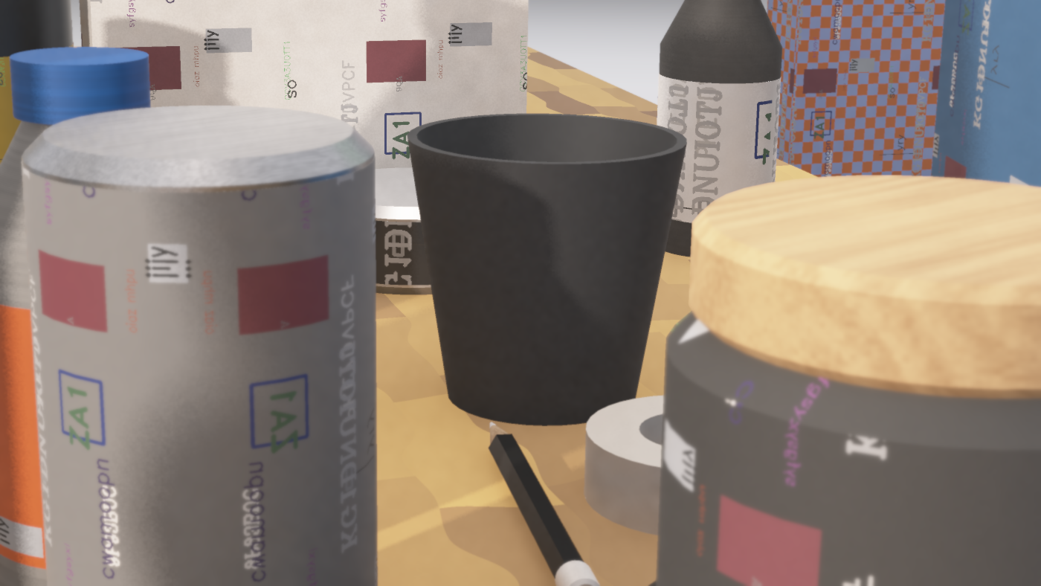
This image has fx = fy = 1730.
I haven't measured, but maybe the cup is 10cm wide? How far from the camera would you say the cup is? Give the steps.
Real size ≈ 7.2 cm
Edge pixels: (428, 269), (661, 269)
Size in the image = 661 − 428 = 233 px
Depth = focal length × real size / size in the image = 1730 × 7.2 / 233 = 53.5 cm
